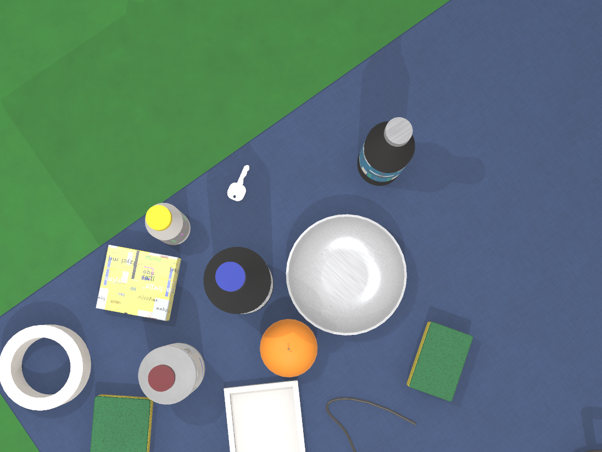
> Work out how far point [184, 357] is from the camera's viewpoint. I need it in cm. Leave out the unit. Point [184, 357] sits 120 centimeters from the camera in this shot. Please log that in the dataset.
120
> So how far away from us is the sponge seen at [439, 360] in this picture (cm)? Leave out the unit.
130
